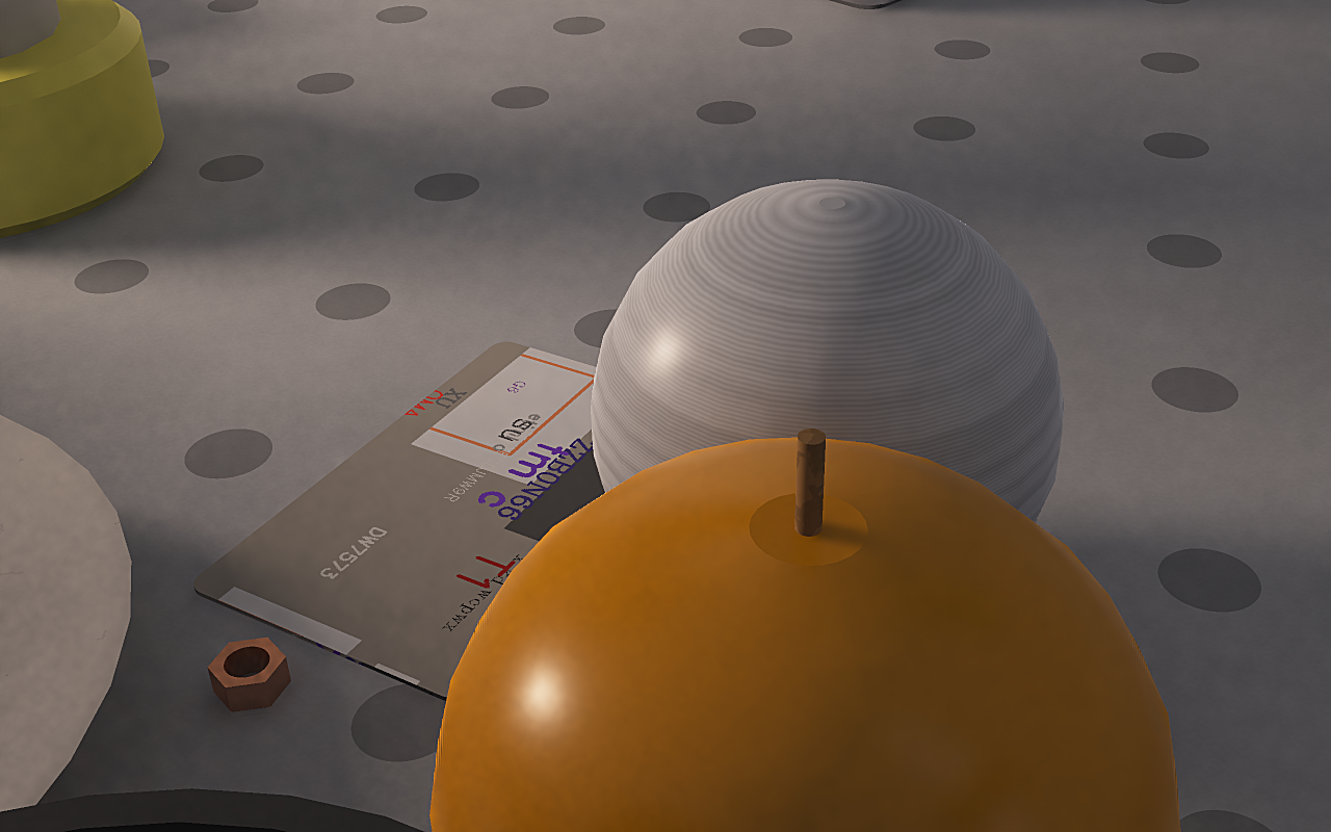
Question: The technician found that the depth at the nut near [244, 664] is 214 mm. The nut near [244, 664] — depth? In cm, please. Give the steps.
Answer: Distance from the camera = 21.4 cm (as stated)
No estimate is needed, so the answer is 21.4 cm.
